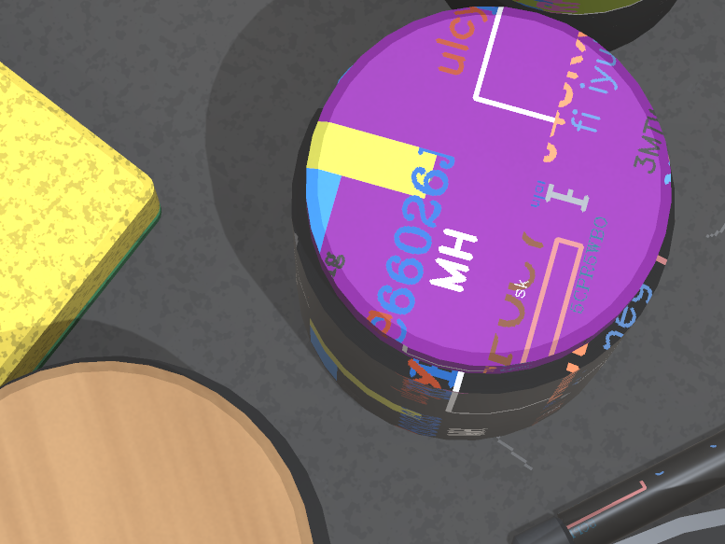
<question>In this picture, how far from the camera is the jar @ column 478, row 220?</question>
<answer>50.2 centimeters.</answer>
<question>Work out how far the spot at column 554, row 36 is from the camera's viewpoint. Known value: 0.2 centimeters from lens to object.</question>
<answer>That 0.2 centimeters doesn't fit this picture. I'd estimate 50.7 centimeters.</answer>
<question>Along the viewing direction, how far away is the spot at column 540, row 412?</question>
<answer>57.8 centimeters.</answer>
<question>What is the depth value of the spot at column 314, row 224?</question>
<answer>50.3 centimeters.</answer>
